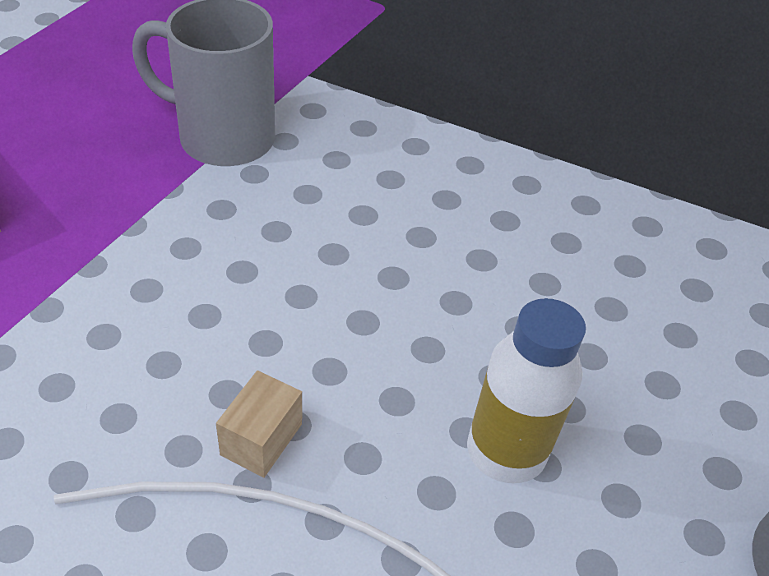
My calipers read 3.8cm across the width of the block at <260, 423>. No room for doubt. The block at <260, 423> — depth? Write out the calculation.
True size ≈ 3.8 cm, as given
Endpoints: (232, 402), (288, 442)
Size in pixels = sqrt((288 - 232)^2 + (442 - 402)^2) = 69 px
Focal length ≈ 860 px
Distance from the camera = focal length * true size / size in pixels = 860 * 3.8 / 69 = 47.4 cm
